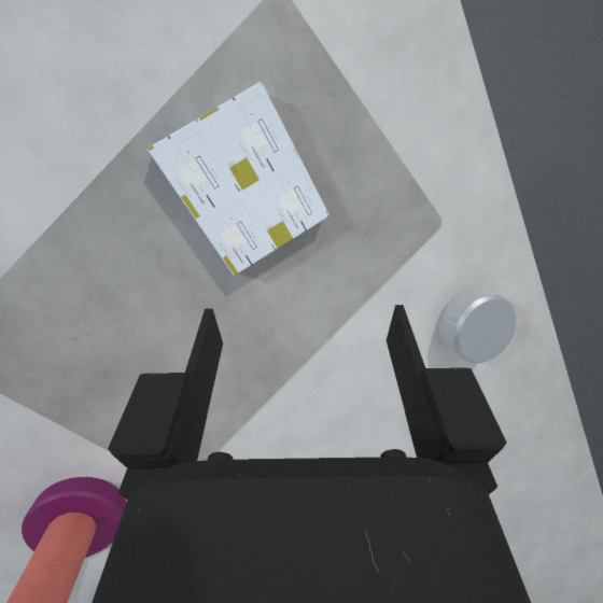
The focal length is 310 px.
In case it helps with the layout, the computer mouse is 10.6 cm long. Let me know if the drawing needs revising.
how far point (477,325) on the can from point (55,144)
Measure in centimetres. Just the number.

43.7

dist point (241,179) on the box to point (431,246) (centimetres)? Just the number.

22

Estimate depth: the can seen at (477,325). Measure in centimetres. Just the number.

35.3

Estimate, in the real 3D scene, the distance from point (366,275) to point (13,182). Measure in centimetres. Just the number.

32.1

